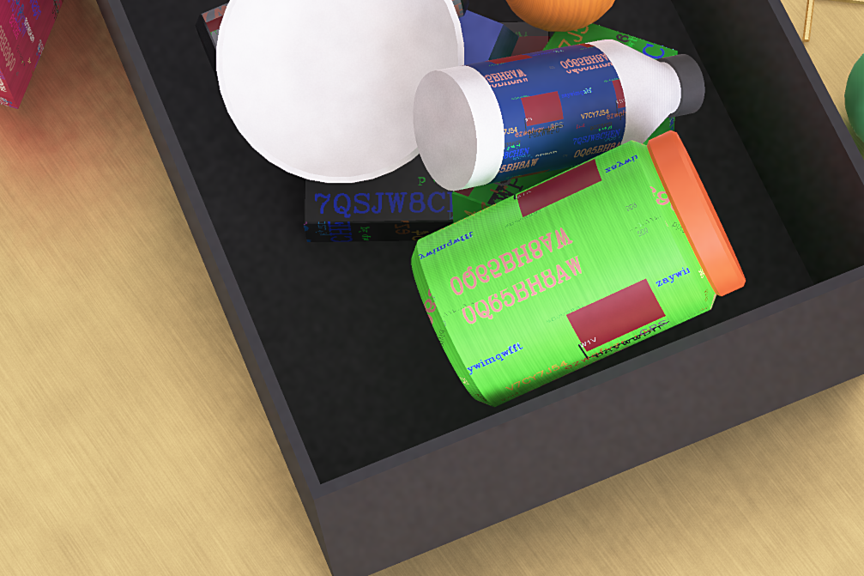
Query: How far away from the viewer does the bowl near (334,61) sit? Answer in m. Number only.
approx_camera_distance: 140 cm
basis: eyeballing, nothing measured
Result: 1.322
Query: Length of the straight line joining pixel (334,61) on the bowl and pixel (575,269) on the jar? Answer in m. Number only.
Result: 0.198
